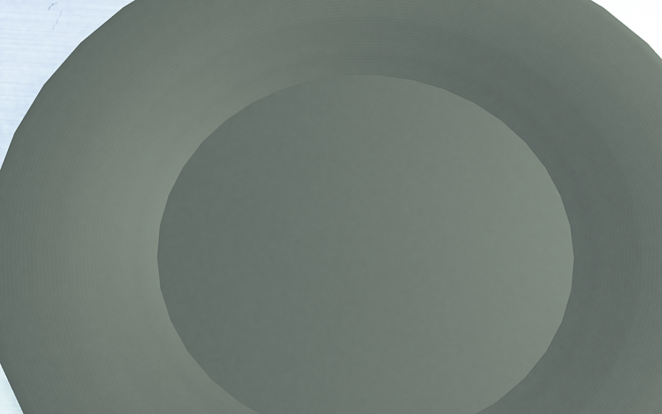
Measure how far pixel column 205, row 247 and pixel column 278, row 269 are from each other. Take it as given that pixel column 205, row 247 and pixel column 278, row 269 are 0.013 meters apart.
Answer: 0.013 meters
